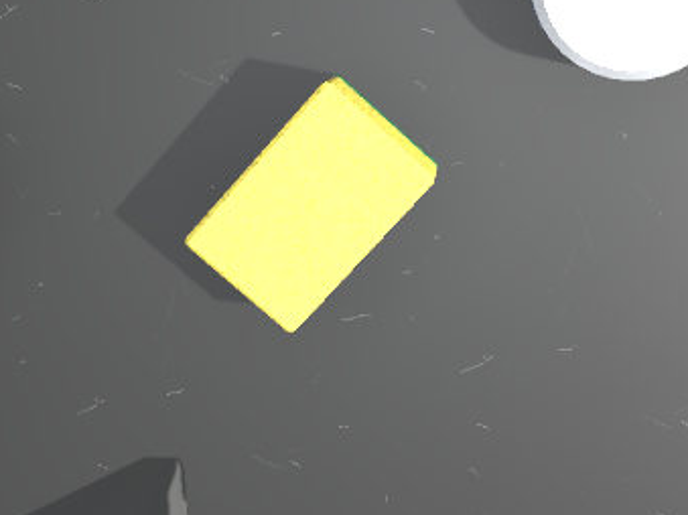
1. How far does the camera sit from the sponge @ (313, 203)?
The depth is 42.2cm.
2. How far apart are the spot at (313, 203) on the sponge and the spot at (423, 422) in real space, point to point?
It comes to 12.9cm.
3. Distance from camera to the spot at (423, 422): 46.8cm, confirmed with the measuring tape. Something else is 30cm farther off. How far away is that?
That comes to 76.8cm.
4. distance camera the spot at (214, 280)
It's 46.3cm away.
